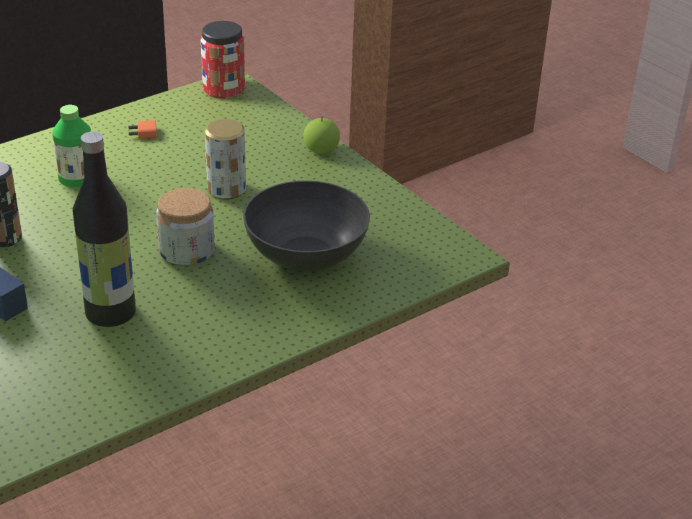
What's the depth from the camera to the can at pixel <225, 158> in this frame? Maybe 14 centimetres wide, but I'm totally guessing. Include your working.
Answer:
True size ≈ 6.4 cm
Edge pixels: (206, 159), (245, 158)
Apparent size = √((245 - 206)² + (159 - 158)²) = 39 px
Focal length ≈ 1220 px
Depth = focal length · true size / apparent size = 1220 · 6.4 / 39 = 200.2 cm
